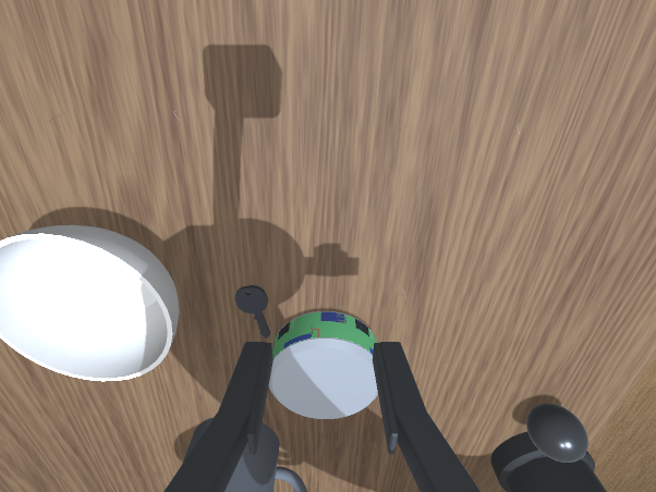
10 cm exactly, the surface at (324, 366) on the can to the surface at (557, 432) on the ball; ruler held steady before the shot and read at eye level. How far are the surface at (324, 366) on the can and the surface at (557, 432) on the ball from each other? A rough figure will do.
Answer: 10 cm
